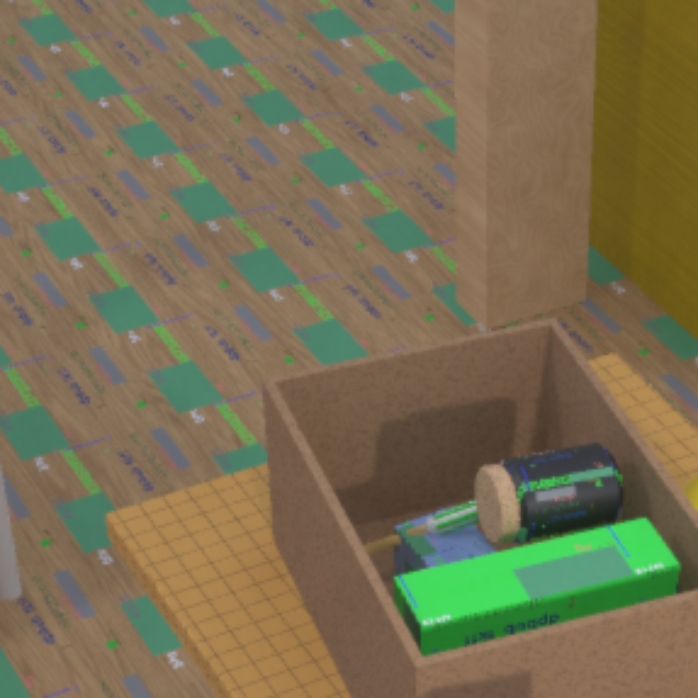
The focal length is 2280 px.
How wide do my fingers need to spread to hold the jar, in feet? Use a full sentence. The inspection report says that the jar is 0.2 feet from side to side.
The true width of the jar is 0.2 feet.
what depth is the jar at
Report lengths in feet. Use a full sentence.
The jar sits 5.3 feet from the camera.
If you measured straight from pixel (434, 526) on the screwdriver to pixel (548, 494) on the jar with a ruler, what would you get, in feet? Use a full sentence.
The vector from pixel (434, 526) on the screwdriver to pixel (548, 494) on the jar has a length of 0.4 feet.
